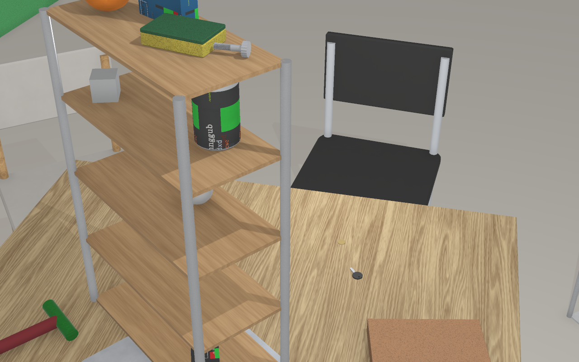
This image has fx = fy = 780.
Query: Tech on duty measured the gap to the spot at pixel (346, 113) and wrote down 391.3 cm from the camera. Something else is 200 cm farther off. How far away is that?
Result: 591.3 cm
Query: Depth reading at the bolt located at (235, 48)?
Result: 113.7 cm
